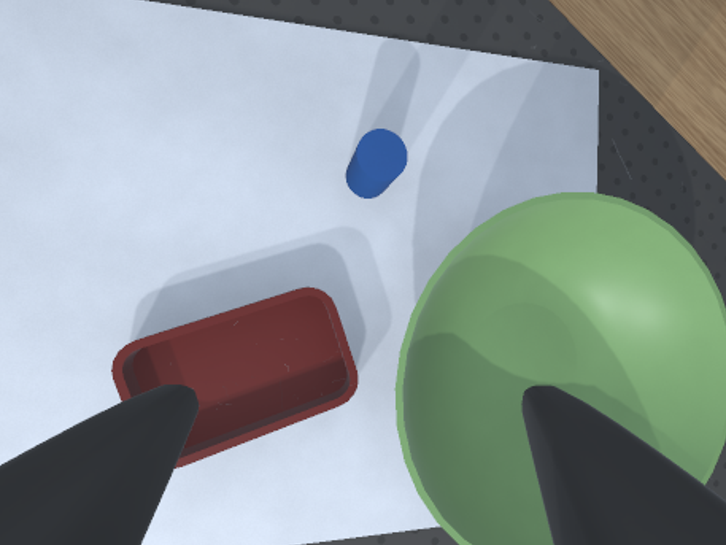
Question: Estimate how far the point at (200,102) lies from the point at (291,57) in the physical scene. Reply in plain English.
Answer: About 0.048 m.

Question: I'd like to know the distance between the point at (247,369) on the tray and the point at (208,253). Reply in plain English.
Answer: They're about 0.057 m apart.

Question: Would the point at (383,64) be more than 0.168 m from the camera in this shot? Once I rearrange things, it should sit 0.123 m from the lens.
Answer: yes

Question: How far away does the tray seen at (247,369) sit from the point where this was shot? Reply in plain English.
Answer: Looks like 0.221 m.

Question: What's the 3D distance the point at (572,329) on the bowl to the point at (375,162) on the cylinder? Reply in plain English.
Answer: About 0.147 m apart.

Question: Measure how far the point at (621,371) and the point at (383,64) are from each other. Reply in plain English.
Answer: roughly 0.21 m

